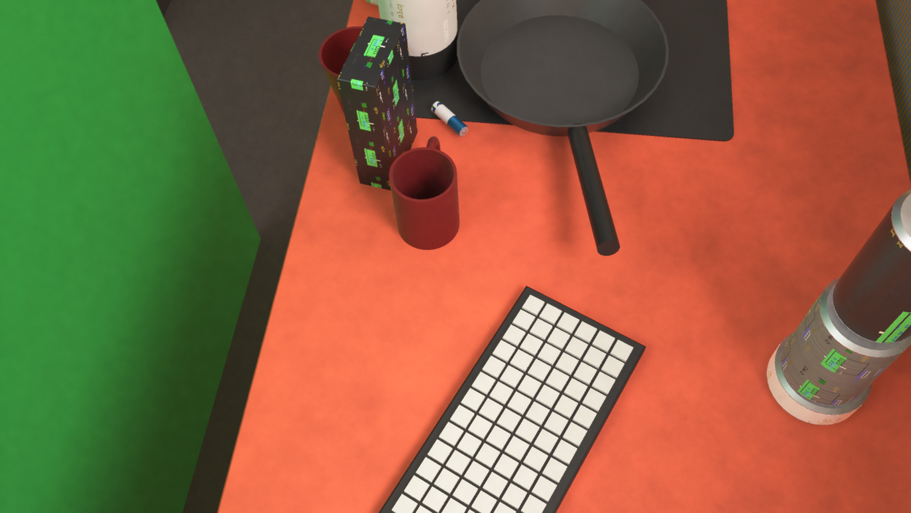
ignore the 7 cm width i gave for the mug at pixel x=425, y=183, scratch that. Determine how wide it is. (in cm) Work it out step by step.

Distance: about 80.7 cm
Edge pixels: (393, 199), (458, 188)
Apparent size = sqrt((458 - 393)^2 + (199 - 188)^2) = 66 px
Focal length: about 830 px
Real size = distance * apparent size / focal length = 80.7 * 66 / 830 = 6.4 cm
